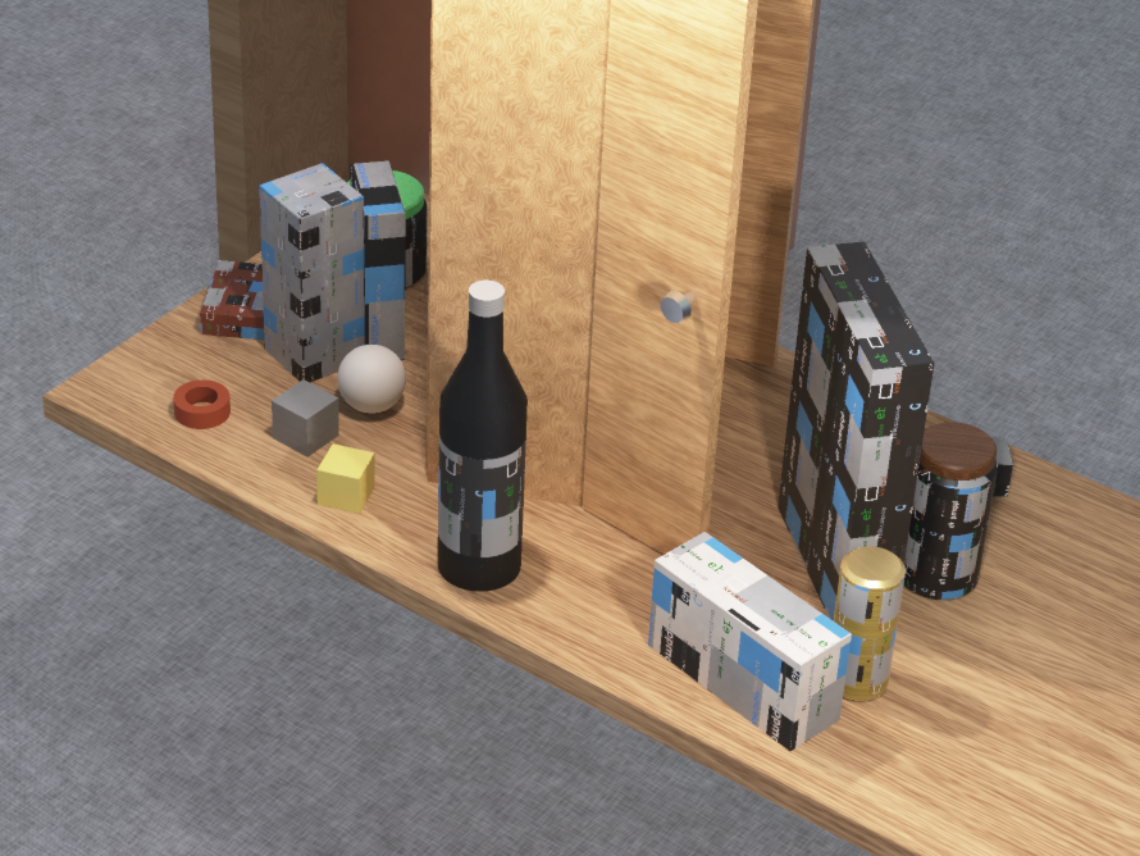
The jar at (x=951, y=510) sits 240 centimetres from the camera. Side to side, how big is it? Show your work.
Distance = 240.0 cm, as given
Endpoints: (914, 506), (987, 517)
Size in the image = sqrt((987 - 914)**2 + (517 - 506)**2) = 74 px
Focal length ~ 2700 px
Physical size = distance * size in the image / focal length = 240.0 * 74 / 2700 = 6.6 cm
